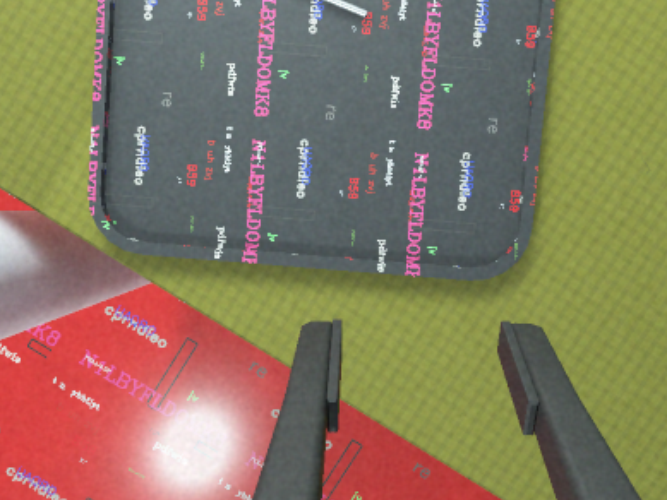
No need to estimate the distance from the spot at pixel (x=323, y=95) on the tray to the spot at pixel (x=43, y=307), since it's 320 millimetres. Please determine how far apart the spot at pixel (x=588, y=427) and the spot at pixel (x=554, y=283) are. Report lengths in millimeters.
422 millimetres.
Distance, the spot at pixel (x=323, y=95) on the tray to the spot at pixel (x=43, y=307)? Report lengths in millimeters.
320 millimetres.
